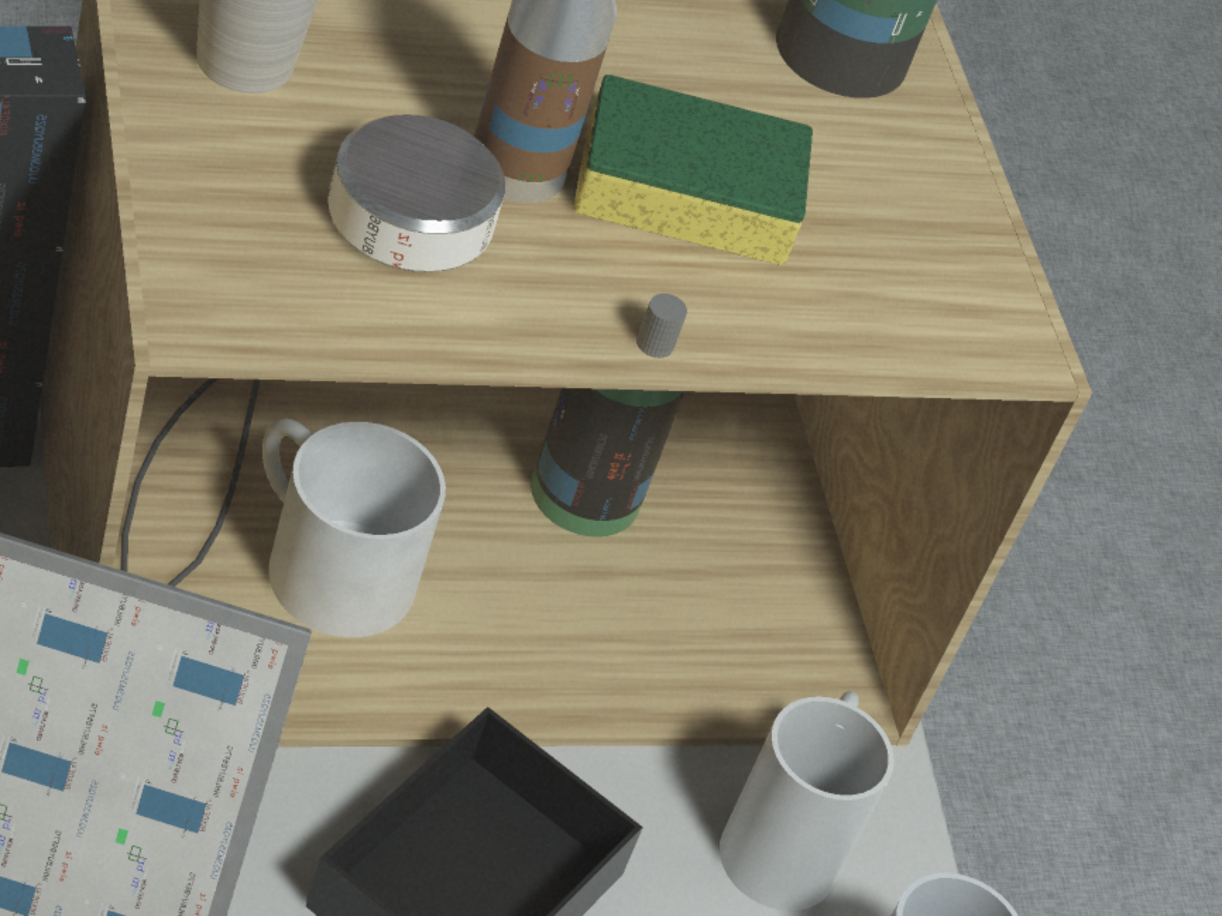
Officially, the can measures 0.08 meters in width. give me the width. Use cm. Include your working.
Actual size = 8.0 cm (given)
No estimate is needed, so the answer is 8.0 cm.
